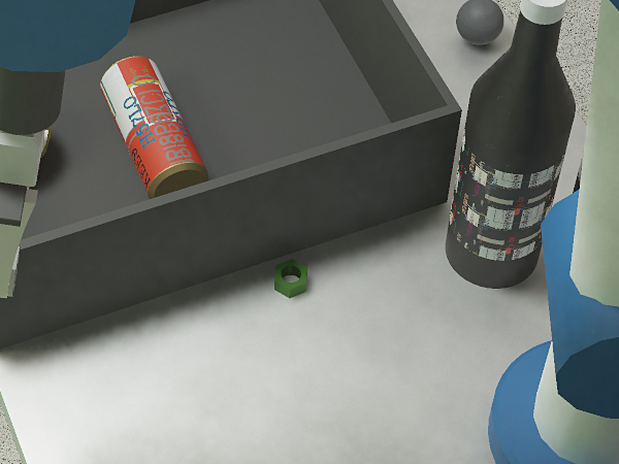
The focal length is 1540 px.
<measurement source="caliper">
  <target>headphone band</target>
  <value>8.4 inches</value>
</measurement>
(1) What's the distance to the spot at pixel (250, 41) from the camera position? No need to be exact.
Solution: 55 inches
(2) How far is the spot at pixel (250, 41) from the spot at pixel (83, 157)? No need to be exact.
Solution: 8 inches
